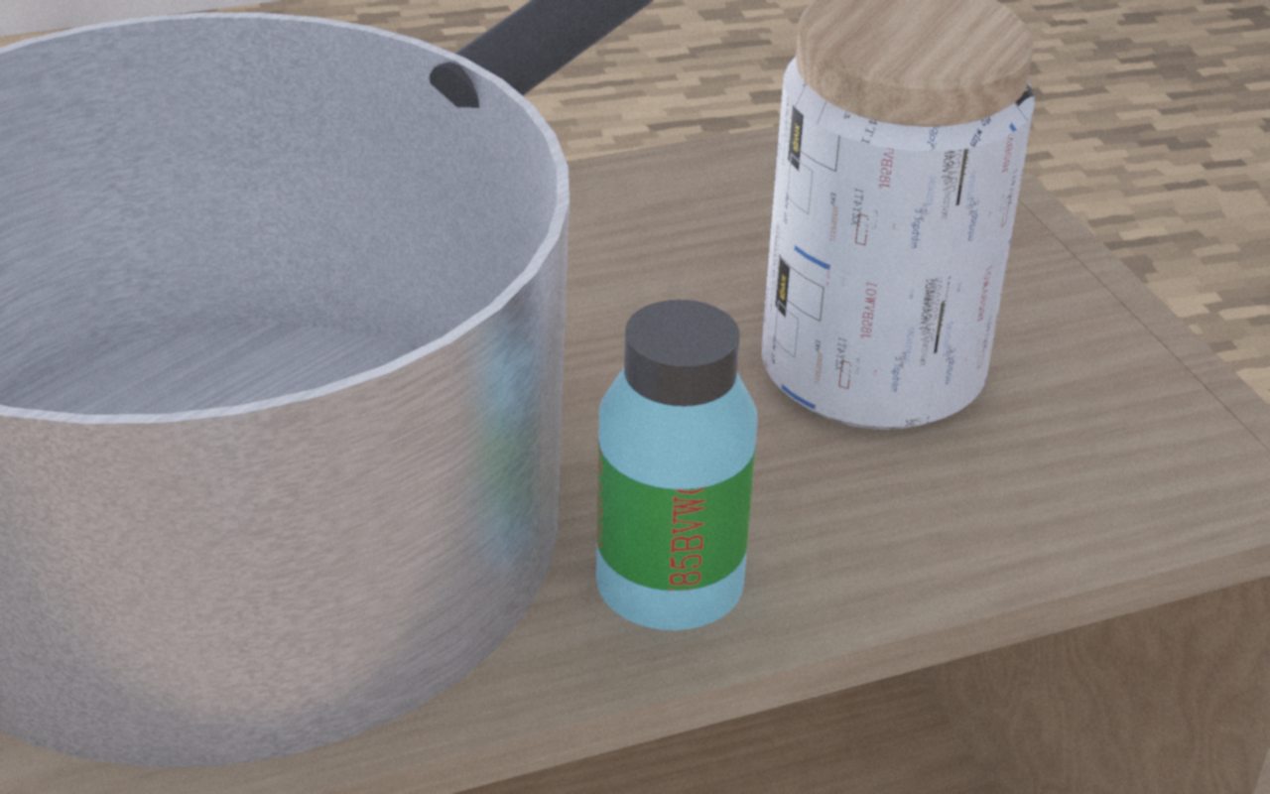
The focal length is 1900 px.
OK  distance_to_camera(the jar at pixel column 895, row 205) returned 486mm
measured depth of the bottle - 440mm.
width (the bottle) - 37mm.
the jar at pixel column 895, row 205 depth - 486mm.
